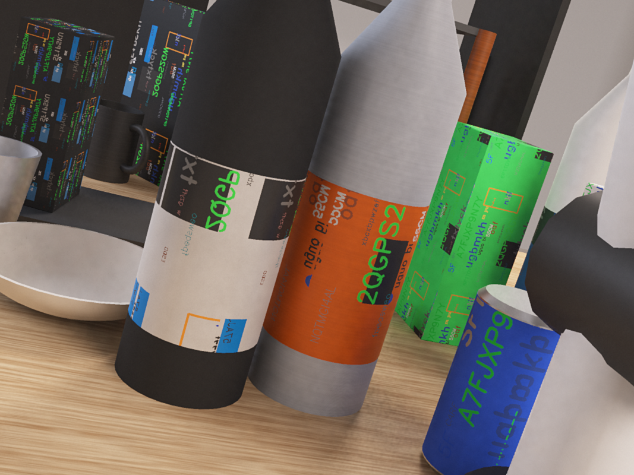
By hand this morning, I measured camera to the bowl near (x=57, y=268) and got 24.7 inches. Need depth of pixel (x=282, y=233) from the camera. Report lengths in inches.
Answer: Around 19 inches
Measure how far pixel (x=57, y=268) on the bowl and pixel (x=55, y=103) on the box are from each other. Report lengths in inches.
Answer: Around 7 inches
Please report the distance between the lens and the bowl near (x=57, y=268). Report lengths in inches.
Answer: 24.7 inches
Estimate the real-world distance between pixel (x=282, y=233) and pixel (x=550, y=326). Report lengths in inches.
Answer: Around 6.3 inches
